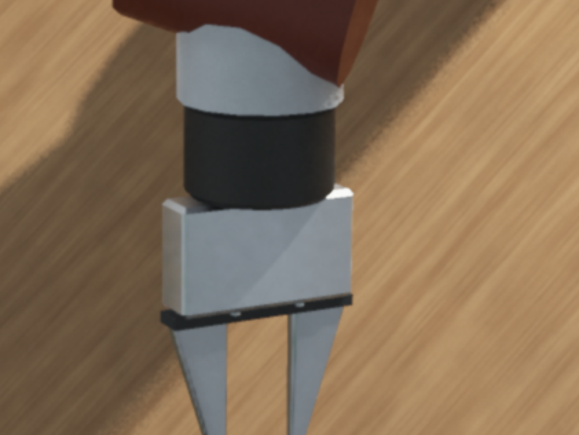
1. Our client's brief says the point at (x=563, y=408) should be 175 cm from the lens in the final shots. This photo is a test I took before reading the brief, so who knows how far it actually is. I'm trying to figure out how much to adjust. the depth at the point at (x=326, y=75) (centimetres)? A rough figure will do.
93
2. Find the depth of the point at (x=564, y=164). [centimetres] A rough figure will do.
132
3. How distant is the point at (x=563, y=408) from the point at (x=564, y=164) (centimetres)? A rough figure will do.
15
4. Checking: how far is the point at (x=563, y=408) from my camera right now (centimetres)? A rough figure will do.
128
